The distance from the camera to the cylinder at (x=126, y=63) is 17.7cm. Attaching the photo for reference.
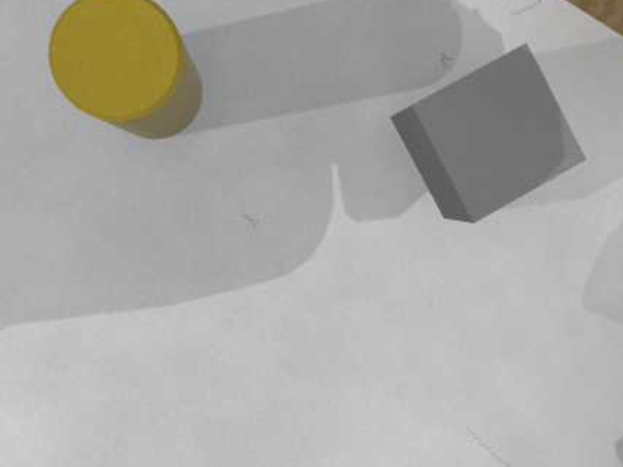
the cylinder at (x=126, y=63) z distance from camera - 17.7cm
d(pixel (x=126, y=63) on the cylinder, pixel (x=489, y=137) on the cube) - 9.5cm
